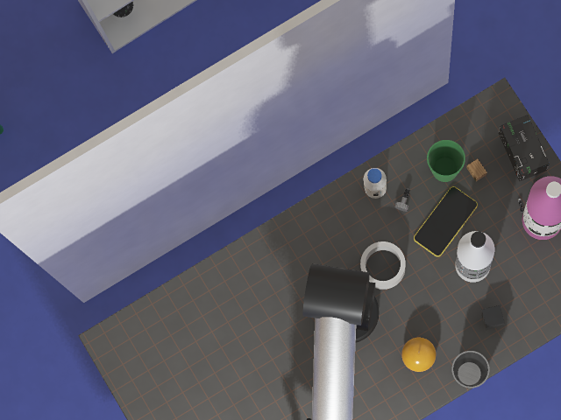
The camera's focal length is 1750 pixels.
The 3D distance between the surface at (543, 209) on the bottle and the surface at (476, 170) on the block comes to 1 foot.
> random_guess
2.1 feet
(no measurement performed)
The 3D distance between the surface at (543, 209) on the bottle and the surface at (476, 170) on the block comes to 1 foot.
